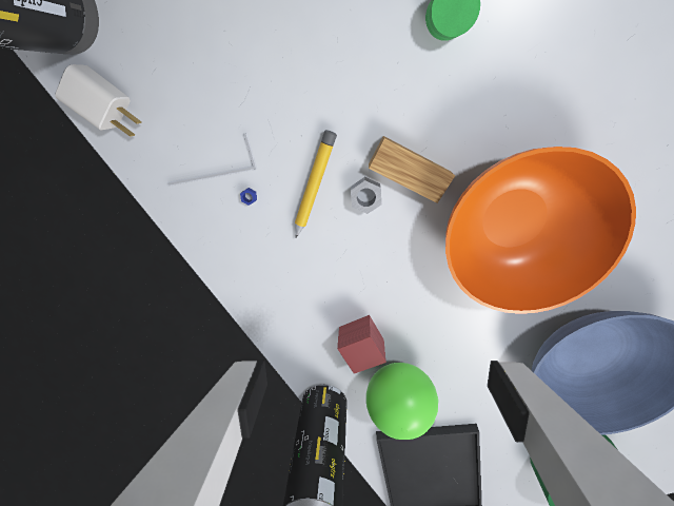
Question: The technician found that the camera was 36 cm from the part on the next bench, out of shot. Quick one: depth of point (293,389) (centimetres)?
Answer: 42

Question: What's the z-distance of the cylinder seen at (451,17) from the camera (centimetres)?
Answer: 24

